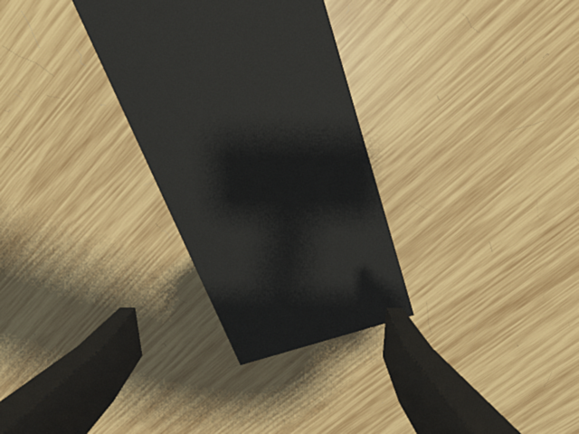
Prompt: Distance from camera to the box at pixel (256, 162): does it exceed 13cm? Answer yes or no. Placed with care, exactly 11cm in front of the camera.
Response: No

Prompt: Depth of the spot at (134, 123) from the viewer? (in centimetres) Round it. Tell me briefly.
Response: The depth is 11cm.

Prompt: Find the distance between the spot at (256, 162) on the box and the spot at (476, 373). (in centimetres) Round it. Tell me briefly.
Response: Straight line: 15cm.

